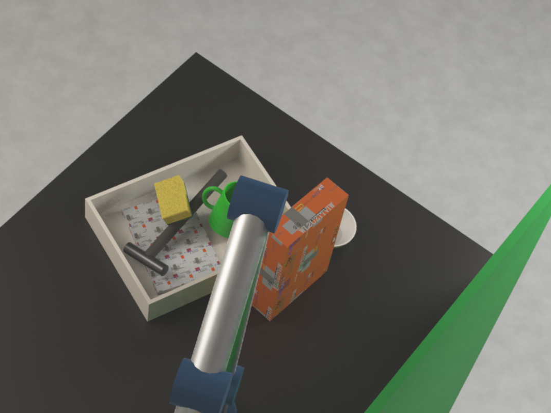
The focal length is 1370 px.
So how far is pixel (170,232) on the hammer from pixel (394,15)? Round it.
1.9 meters

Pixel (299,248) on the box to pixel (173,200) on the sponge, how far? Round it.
0.4 meters

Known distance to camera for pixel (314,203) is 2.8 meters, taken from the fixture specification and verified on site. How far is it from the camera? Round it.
2.8 meters

